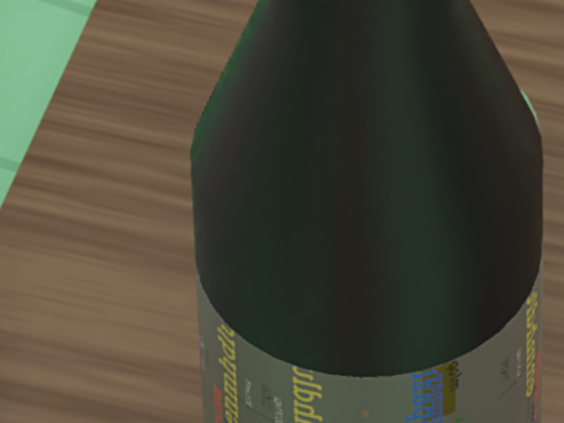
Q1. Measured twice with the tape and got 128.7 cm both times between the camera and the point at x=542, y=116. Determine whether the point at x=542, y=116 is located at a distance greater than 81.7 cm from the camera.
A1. Yes

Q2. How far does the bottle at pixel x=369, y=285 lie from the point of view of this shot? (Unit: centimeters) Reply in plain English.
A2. Depth: 107.3 cm.

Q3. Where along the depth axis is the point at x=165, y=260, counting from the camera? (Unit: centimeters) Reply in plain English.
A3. Depth: 126.4 cm.

